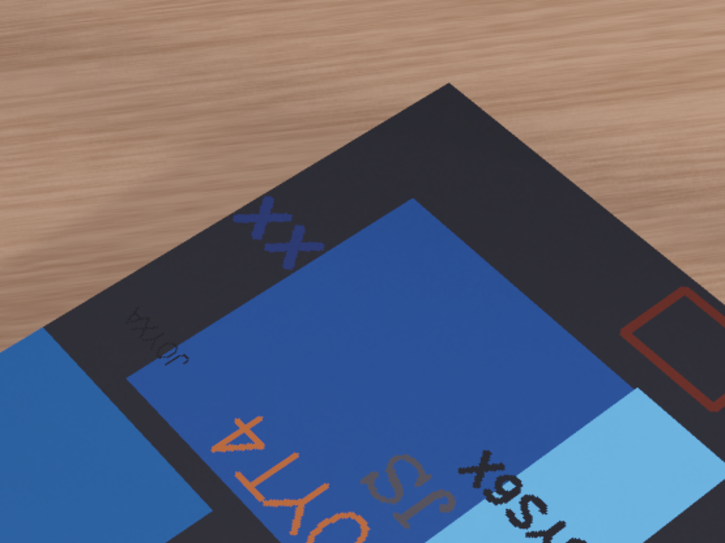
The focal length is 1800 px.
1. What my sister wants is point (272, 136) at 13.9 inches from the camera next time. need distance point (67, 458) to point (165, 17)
about 5.4 inches
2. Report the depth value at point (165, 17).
about 16.5 inches
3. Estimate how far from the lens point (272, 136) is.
about 15.6 inches
